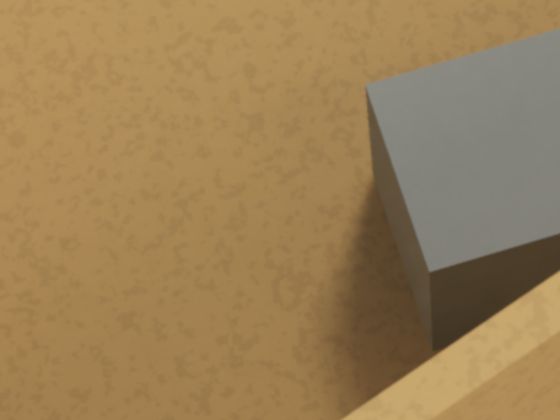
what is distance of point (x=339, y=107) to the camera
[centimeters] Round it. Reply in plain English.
The depth of point (x=339, y=107) is 44 cm.
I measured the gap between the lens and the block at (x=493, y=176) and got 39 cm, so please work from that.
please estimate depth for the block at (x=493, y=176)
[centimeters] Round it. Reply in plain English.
The block at (x=493, y=176) has a depth from the camera of 39 cm.
